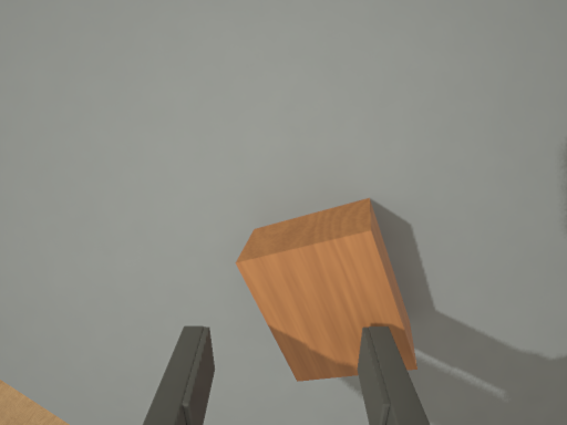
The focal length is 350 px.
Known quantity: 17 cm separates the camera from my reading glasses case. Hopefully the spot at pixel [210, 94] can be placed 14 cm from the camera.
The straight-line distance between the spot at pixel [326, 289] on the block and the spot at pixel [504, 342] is 8.4 cm.
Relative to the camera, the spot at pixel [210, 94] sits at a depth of 12.1 cm.
